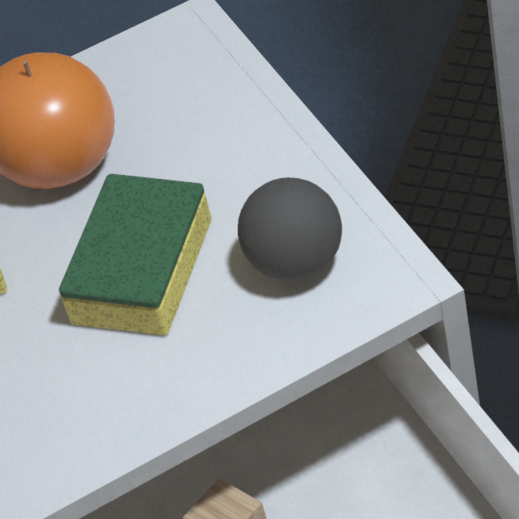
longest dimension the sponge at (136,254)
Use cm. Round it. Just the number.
9
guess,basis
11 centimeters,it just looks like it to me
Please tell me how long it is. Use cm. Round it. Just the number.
9
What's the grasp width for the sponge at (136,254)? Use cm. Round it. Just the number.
6
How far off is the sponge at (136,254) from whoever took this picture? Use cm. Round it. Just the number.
121
